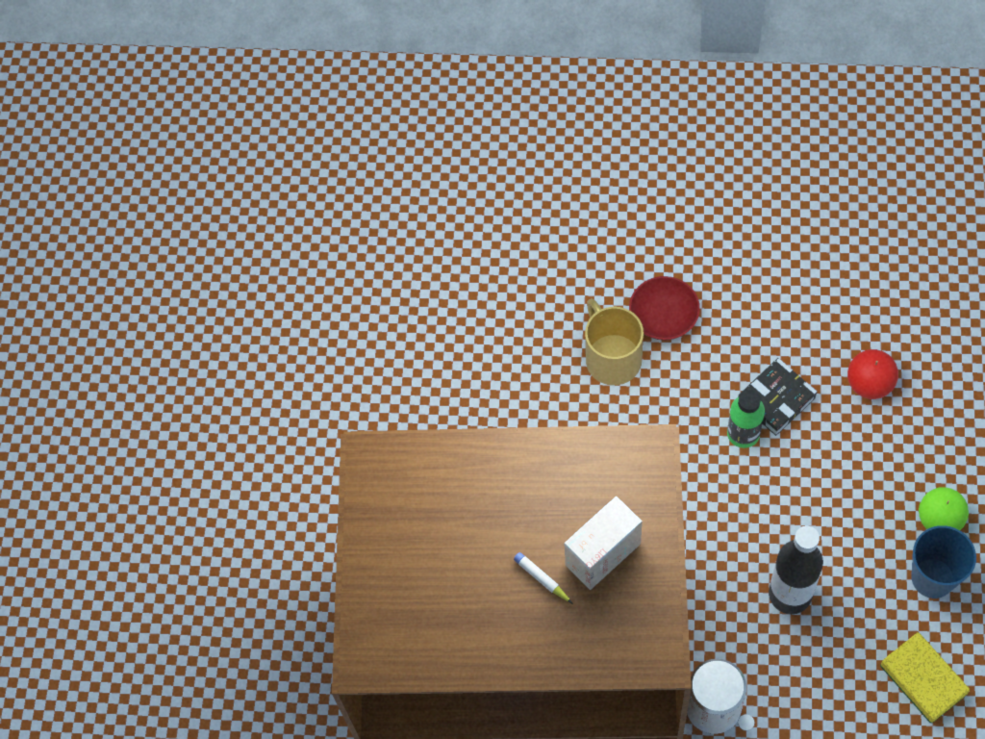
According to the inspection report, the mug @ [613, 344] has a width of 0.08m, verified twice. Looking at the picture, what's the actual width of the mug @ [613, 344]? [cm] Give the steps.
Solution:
Real size ≈ 8.0 cm (as stated)
There's nothing to calculate: the width is 8.0 cm.
